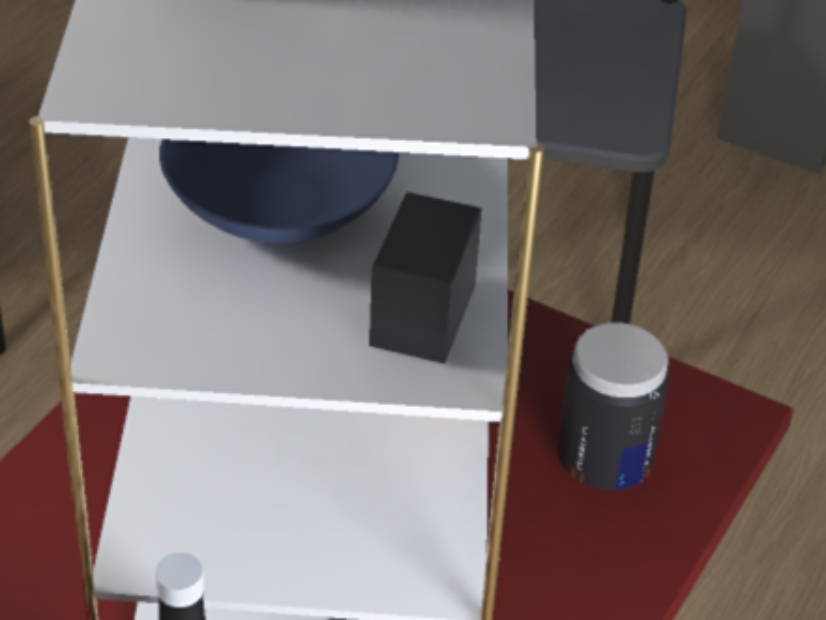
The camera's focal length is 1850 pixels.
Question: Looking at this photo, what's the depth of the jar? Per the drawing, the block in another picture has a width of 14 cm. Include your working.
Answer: Physical size ≈ 8.0 cm
Endpoints: (565, 399), (661, 413)
Size in pixels = √((661 - 565)² + (413 - 399)²) = 97 px
Depth = focal length × physical size / size in pixels = 1850 × 8.0 / 97 = 152.6 cm
